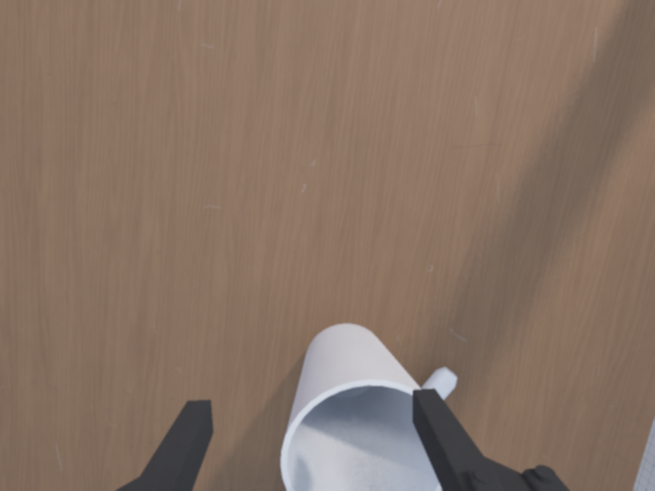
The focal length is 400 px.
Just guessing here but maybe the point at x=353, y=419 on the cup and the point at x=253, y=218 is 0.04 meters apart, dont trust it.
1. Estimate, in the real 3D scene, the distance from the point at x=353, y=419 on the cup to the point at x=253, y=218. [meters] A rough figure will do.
0.16
